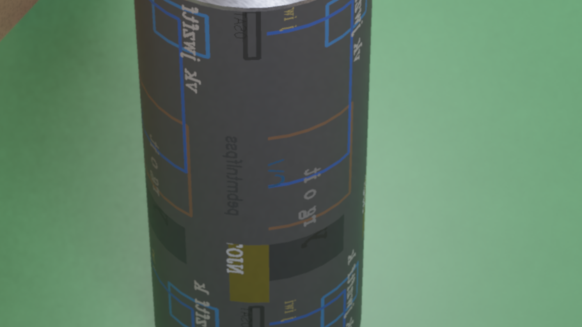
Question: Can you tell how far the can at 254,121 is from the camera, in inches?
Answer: 18.4 in

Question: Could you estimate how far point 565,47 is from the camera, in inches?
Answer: 25 in

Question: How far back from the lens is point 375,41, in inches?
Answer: 25 in

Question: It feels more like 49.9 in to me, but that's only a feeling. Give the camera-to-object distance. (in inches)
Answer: 25 in

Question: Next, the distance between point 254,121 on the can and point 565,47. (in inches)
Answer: 7.5 in

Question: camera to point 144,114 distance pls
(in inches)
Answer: 19.3 in

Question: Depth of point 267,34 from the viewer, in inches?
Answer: 17.7 in

